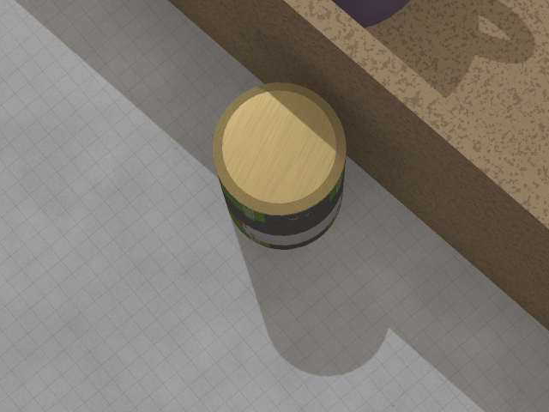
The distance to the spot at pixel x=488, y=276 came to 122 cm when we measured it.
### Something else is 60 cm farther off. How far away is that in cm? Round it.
182 cm

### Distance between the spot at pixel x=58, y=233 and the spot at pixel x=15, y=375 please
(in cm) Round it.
approximately 8 cm

